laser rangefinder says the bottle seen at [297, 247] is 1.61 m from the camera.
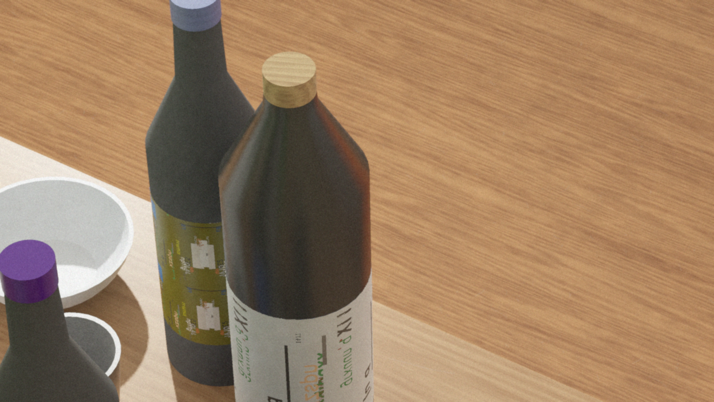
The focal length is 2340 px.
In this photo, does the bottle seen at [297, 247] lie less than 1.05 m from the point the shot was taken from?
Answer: no
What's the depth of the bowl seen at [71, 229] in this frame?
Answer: 1.98 m
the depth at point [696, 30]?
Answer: 3.75 m
